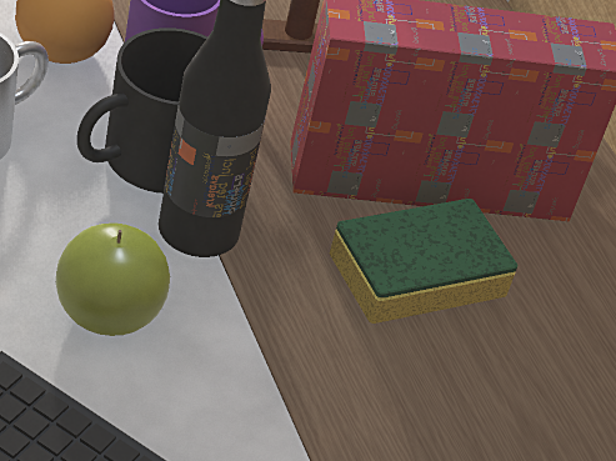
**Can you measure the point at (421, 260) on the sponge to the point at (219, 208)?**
The distance is about 5.8 in.

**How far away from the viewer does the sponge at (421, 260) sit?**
Depth: 47.2 in.

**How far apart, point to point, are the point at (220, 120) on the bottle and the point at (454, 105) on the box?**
Straight line: 7.6 in.

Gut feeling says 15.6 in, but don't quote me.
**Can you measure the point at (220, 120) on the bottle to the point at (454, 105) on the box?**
The distance is about 7.6 in.

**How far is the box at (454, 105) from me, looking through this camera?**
I'd say 48 in.

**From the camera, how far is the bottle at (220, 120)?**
About 44 in.

